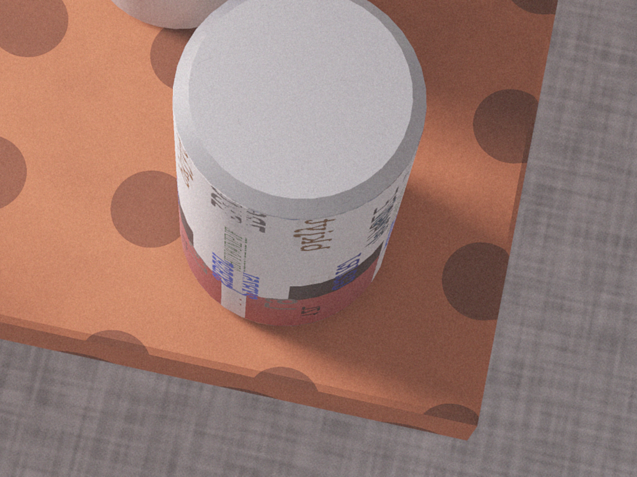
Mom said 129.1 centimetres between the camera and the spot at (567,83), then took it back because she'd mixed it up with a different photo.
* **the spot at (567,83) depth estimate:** 146.2 centimetres
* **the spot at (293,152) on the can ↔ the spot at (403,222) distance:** 13 centimetres
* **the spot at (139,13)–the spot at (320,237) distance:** 14.9 centimetres
